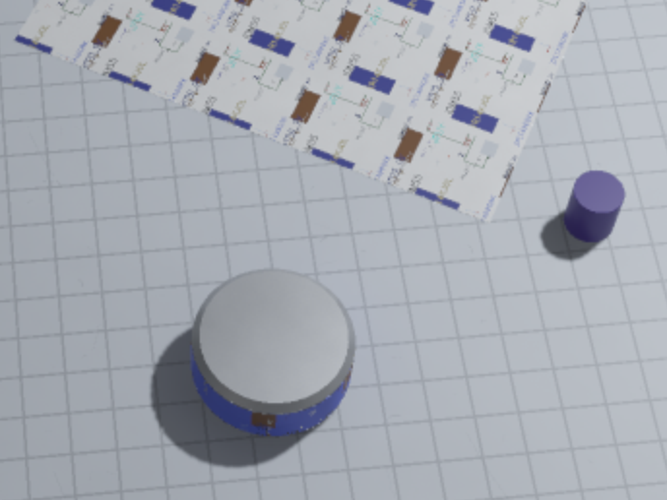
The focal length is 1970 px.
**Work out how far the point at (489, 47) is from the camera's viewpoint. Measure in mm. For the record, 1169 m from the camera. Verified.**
About 1169 millimetres, going by the photo. Is 1169 m a typo?

